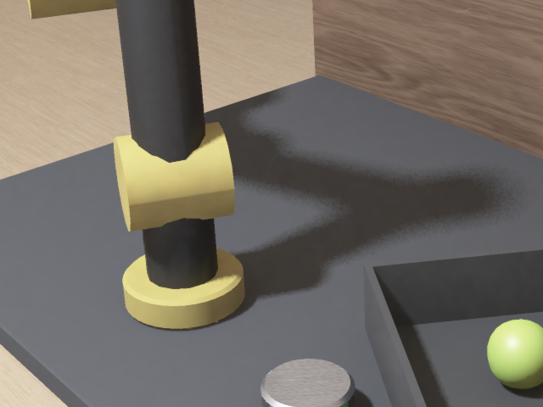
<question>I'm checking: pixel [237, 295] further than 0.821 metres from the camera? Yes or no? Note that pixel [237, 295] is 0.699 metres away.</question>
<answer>no</answer>
